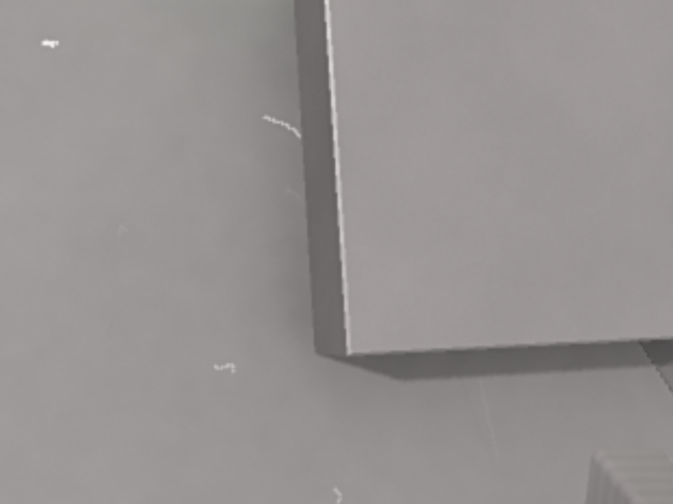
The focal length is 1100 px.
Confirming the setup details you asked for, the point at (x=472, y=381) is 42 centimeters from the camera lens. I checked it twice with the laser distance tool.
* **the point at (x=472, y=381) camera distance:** 42 centimeters.
